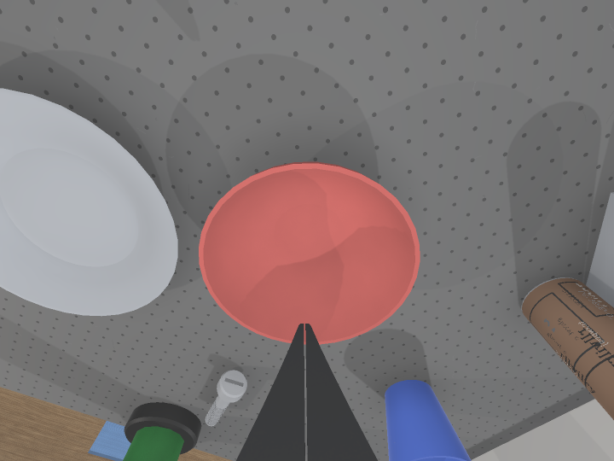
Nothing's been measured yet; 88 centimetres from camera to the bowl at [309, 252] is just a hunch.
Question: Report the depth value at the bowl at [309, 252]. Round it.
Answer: roughly 24 centimetres

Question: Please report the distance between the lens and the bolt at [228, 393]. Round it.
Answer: roughly 30 centimetres

